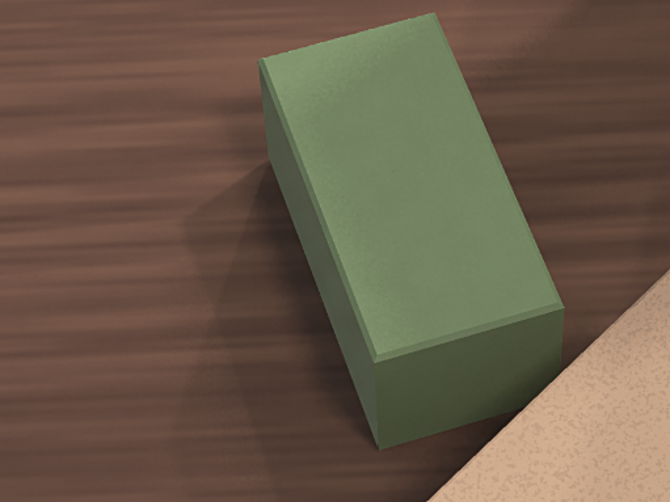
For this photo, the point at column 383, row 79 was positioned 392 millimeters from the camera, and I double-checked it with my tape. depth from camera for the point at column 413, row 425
About 381 millimeters
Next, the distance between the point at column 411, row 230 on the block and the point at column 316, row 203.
About 16 millimeters
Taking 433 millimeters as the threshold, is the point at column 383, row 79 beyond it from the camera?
No
